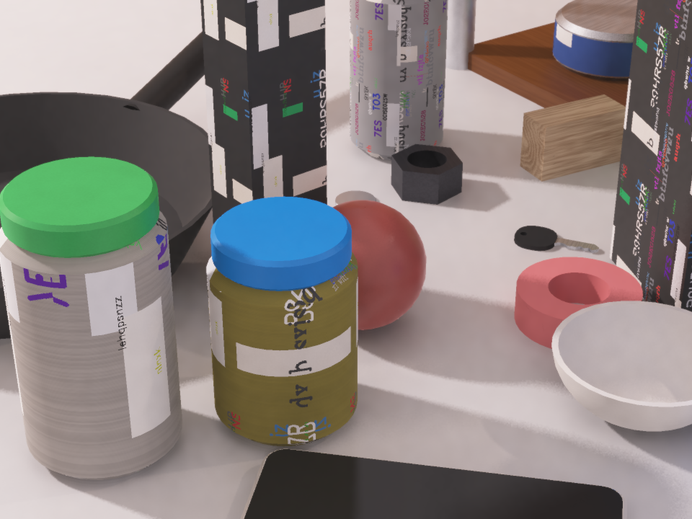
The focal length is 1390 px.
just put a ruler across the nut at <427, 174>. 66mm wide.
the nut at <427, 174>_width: 66mm
